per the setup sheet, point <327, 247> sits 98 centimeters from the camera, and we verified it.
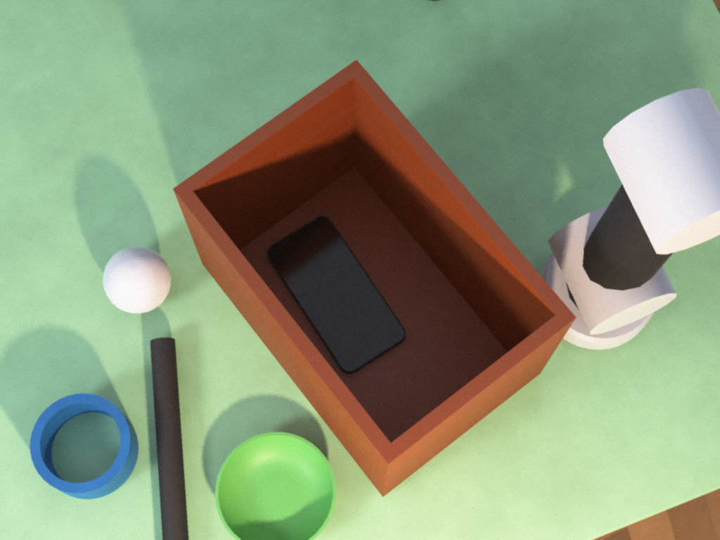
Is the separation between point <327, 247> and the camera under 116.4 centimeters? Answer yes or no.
yes
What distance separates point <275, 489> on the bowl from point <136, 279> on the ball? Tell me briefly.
I get 18.4 centimeters.
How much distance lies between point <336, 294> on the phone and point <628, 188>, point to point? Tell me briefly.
It comes to 29.8 centimeters.
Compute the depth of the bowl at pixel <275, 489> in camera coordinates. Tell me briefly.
Depth: 93.2 centimeters.
